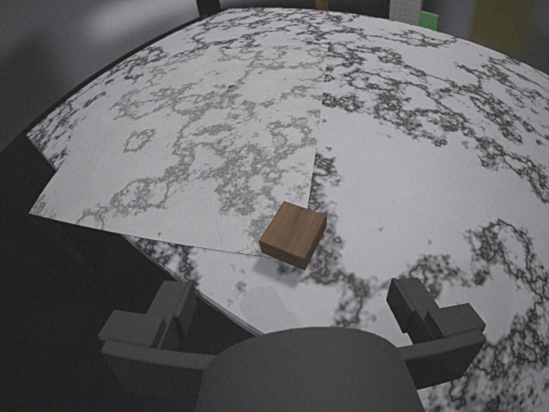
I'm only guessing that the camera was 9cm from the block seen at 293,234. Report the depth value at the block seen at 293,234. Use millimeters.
168 mm.

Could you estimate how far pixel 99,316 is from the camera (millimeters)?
1106 mm.

